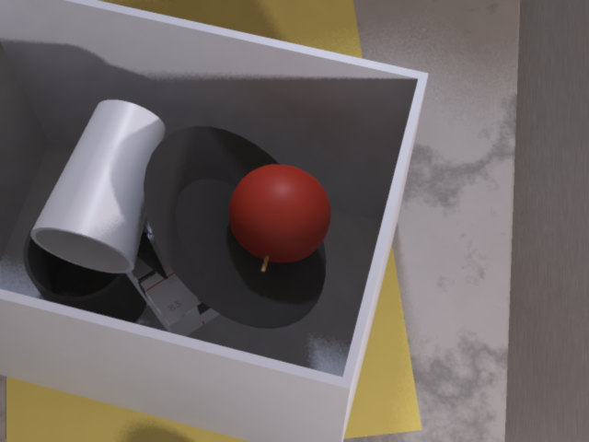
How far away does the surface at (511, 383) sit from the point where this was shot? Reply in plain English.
The surface at (511, 383) sits about 1.702 m away.
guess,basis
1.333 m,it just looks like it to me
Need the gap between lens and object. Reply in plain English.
Roughly 1.702 m from the viewpoint.
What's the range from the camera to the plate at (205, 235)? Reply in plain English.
0.633 m.
